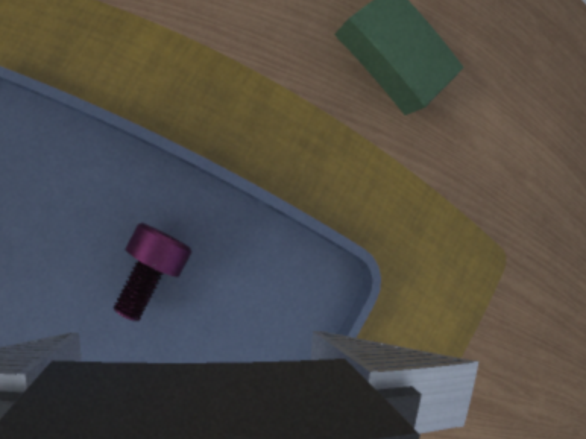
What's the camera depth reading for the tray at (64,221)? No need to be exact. 19 centimetres.
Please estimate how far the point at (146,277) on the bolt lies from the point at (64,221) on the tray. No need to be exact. 6 centimetres.
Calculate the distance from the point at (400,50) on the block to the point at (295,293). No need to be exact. 15 centimetres.
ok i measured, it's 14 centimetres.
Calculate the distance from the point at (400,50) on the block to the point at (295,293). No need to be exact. 14 centimetres.
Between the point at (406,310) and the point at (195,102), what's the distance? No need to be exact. 16 centimetres.
